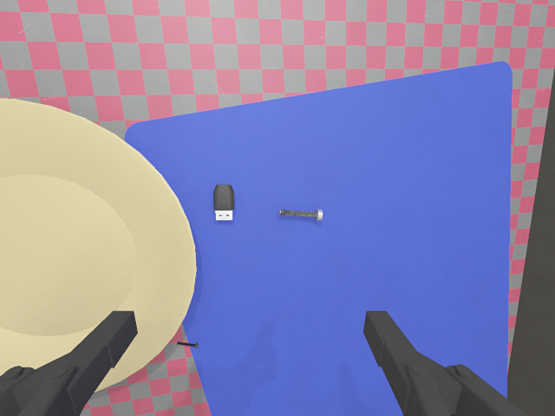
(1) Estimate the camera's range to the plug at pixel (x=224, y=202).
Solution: Approximately 20.6 centimeters
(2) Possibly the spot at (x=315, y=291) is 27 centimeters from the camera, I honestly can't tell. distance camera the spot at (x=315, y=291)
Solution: Approximately 24.8 centimeters
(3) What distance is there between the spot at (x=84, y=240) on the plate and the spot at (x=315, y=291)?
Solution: Approximately 21 centimeters
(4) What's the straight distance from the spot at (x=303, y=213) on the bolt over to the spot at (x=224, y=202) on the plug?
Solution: Approximately 7.1 centimeters
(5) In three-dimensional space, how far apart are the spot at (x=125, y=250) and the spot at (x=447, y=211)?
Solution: Approximately 31.1 centimeters
